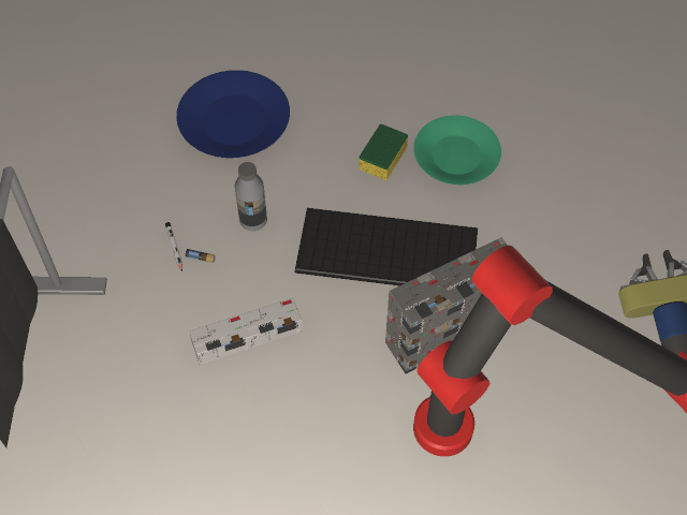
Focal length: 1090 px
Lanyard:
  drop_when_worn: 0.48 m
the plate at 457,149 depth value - 1.99 m.
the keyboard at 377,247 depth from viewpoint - 1.87 m.
